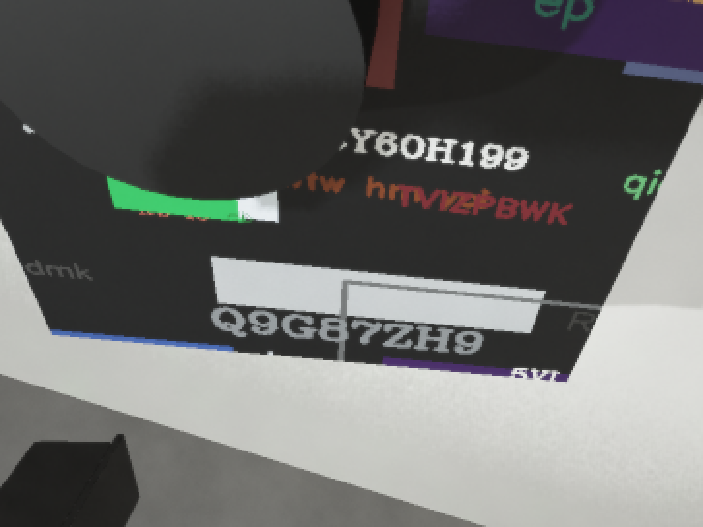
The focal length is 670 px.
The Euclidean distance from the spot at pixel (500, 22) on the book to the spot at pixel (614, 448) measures 8.1 inches.
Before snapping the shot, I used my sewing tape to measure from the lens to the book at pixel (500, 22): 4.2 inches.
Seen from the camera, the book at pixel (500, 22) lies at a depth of 4.2 inches.
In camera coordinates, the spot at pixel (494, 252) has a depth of 5.9 inches.
